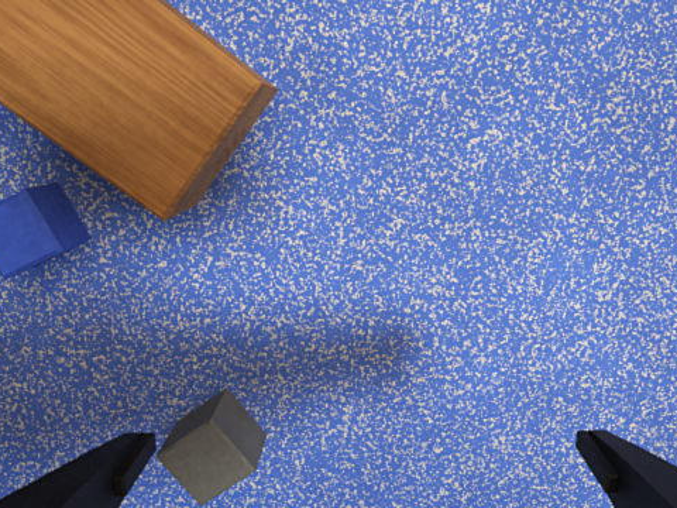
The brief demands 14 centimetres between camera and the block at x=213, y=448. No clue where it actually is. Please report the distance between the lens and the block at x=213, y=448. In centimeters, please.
about 18.6 centimetres
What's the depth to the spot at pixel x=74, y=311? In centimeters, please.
about 20.2 centimetres
